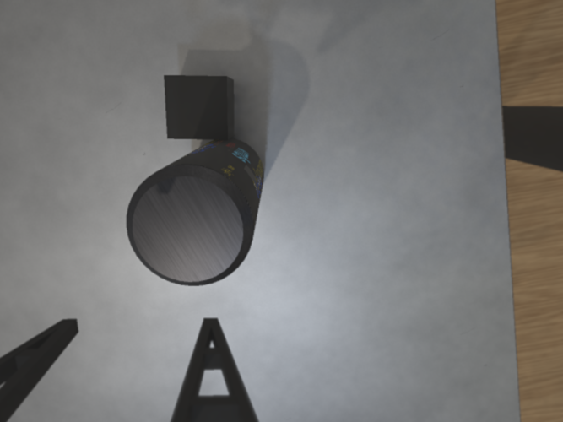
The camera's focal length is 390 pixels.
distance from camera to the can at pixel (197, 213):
0.156m.
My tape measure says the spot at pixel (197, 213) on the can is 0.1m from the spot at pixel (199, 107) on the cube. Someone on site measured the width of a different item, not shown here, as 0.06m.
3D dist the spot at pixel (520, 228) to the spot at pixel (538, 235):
0.049m.
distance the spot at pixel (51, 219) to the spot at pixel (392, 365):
0.284m.
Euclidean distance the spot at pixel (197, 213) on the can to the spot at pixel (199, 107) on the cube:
0.1m.
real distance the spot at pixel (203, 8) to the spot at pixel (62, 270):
0.212m.
